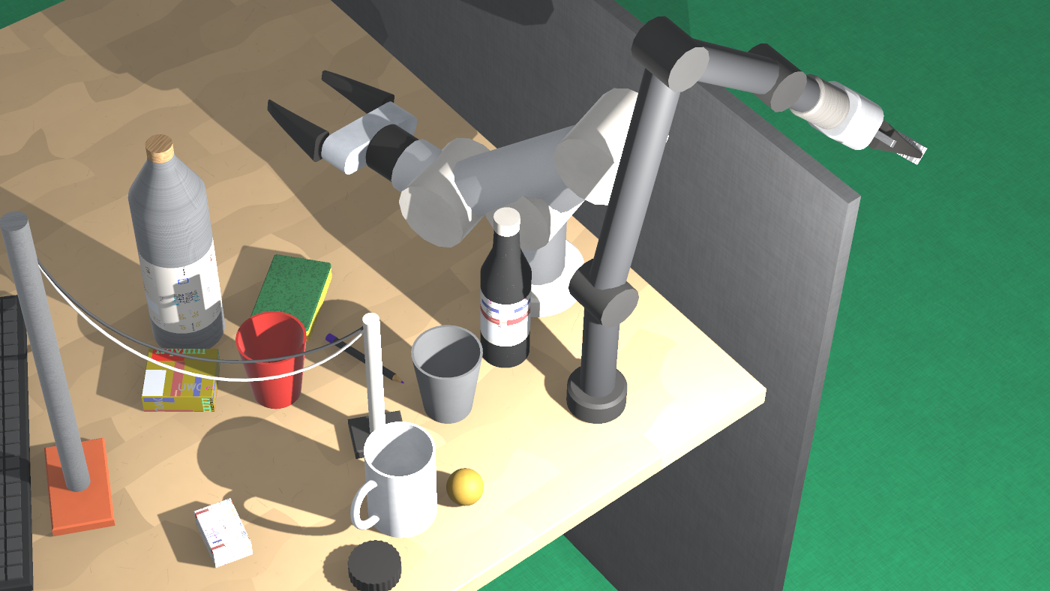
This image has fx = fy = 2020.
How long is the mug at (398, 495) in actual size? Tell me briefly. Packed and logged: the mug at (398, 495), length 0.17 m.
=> 0.17 m, going by the figure you gave.
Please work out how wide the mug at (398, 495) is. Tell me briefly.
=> 0.11 m
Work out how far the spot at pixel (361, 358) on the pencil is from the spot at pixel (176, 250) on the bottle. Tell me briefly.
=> 0.35 m
